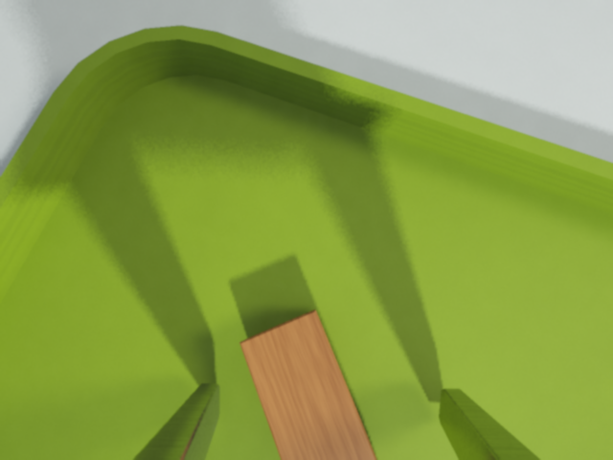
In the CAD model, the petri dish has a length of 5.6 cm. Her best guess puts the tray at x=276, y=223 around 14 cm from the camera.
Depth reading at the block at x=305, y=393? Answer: 10.1 cm.
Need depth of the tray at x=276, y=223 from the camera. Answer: 12.7 cm.
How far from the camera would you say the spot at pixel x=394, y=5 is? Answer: 15.3 cm.
